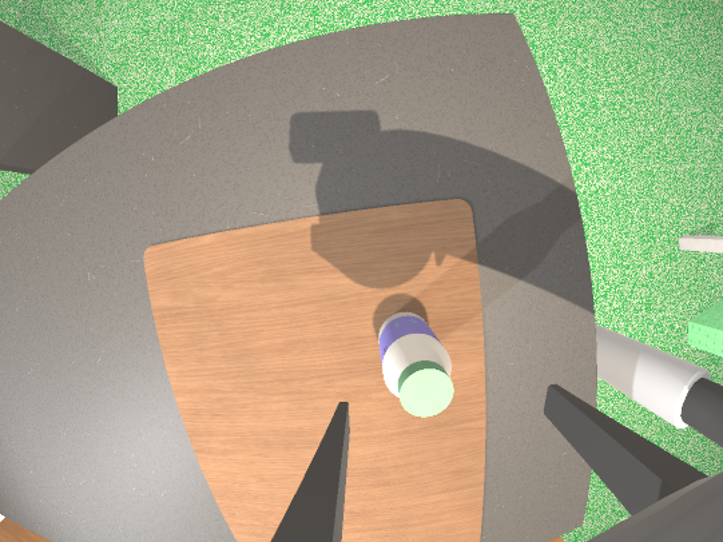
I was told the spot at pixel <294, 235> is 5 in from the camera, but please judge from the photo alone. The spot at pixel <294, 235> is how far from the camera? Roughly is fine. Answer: About 11 in
